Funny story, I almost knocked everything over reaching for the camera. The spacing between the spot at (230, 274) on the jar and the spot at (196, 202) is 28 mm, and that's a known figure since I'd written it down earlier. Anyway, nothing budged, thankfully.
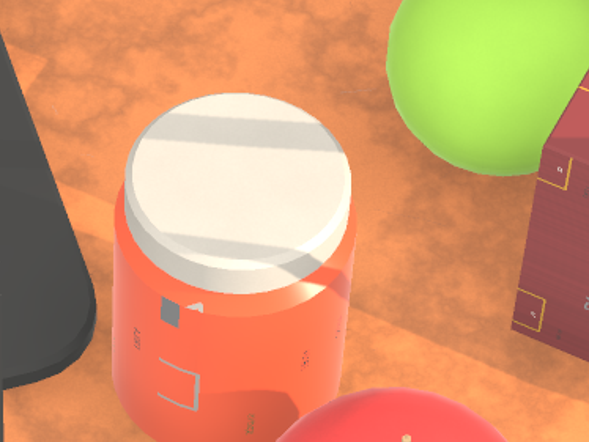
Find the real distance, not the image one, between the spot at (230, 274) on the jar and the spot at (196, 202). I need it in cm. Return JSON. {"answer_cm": 2.8}
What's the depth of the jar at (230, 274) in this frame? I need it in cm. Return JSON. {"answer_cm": 108.5}
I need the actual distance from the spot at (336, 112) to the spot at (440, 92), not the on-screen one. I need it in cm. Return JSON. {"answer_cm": 7.4}
